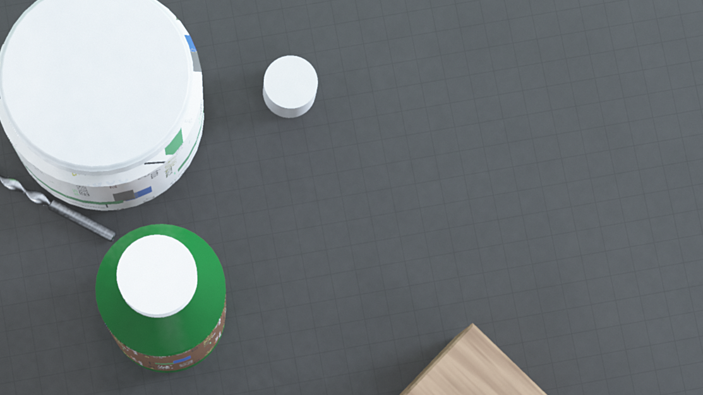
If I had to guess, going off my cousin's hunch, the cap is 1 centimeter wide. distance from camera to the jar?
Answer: 89.4 centimeters
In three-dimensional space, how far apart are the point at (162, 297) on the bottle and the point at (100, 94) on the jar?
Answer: 11.7 centimeters
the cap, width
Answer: 2.4 centimeters
